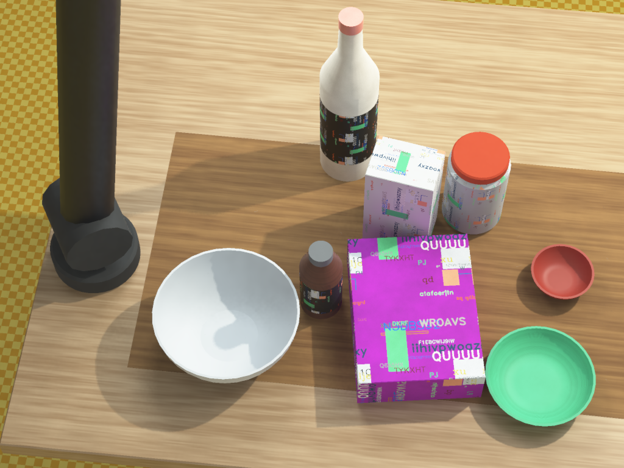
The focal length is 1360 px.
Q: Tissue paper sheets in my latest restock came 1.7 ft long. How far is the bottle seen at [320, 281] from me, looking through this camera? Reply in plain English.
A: 5.5 ft or so.
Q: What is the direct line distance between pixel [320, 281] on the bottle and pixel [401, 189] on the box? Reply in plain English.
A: My estimate is 0.5 ft.
